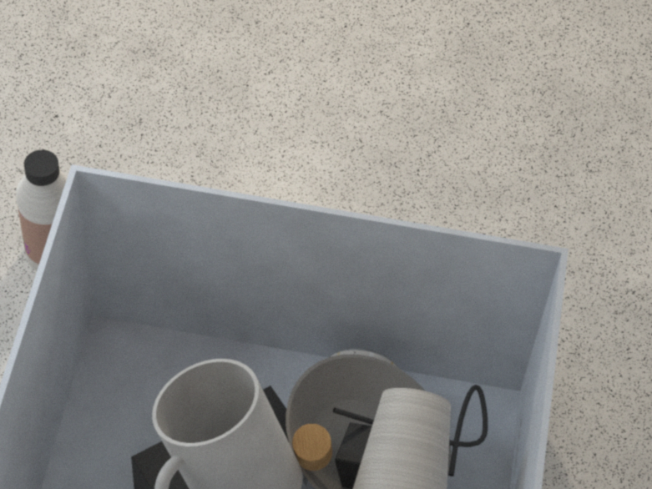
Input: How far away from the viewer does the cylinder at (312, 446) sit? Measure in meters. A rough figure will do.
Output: 1.3m
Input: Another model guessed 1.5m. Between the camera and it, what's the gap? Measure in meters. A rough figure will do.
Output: 1.3m
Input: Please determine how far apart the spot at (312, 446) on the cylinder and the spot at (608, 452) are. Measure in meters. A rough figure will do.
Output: 0.3m
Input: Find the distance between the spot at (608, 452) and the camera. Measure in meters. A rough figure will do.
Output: 1.5m
